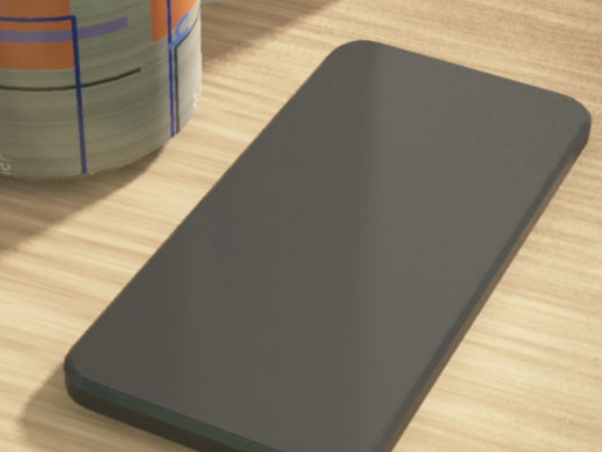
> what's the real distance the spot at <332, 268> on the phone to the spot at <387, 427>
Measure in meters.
0.051
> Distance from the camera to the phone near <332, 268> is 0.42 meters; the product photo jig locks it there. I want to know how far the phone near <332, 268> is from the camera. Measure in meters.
0.42
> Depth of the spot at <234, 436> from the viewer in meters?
0.378
